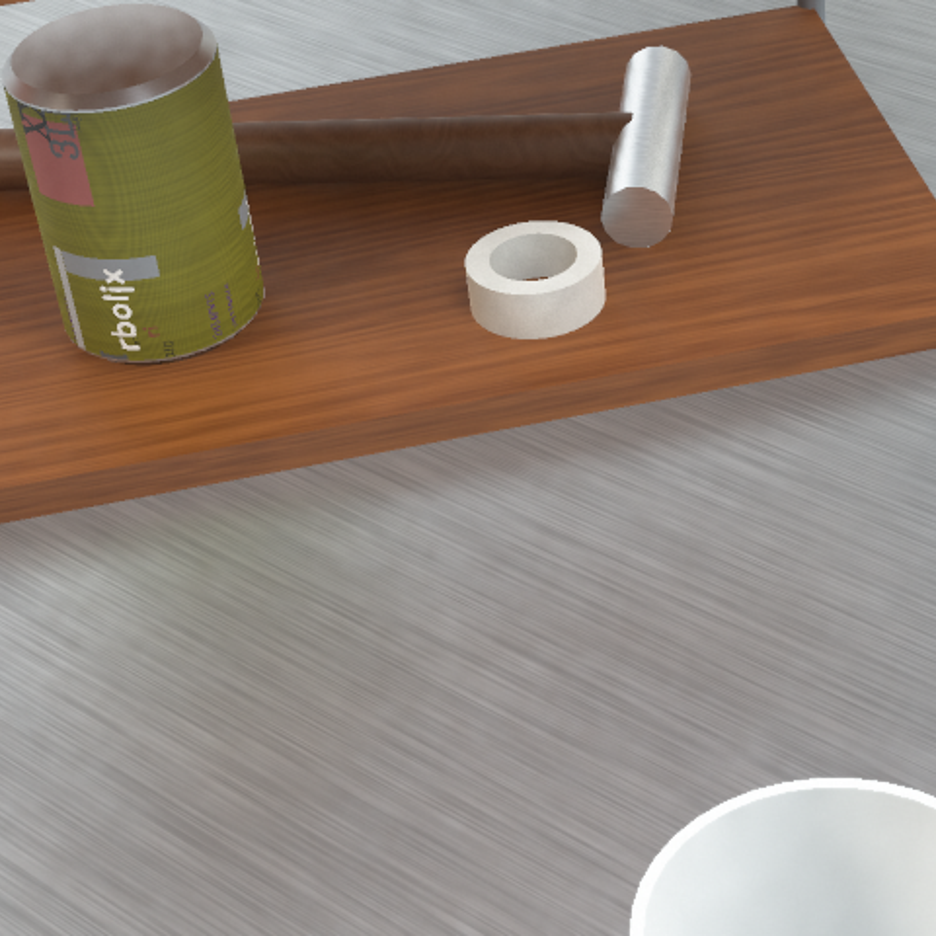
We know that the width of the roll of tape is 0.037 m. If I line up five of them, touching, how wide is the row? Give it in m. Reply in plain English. Going by the figure you gave, it's 0.185 m.
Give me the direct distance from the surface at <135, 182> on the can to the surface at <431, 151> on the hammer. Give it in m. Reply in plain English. A straight line from the surface at <135, 182> on the can to the surface at <431, 151> on the hammer would be 0.118 m long.
